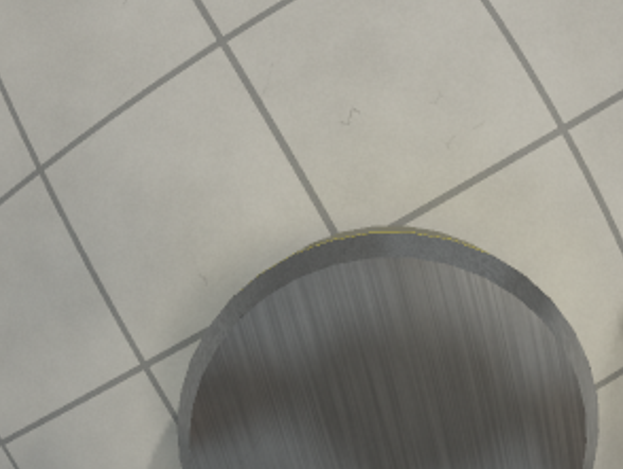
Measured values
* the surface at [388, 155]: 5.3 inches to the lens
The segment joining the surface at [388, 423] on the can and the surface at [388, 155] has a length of 2.4 inches.
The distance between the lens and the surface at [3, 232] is 5.9 inches.
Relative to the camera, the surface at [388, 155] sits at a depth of 5.3 inches.
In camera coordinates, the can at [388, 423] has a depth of 4 inches.
